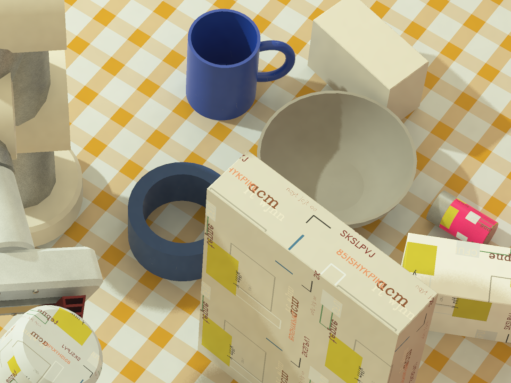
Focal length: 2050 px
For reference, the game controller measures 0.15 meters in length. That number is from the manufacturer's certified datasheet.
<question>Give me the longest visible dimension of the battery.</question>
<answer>0.06 meters</answer>
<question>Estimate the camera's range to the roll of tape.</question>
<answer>1.95 meters</answer>
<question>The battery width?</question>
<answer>0.03 meters</answer>
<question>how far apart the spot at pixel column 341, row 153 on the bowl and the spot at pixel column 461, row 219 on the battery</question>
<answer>0.14 meters</answer>
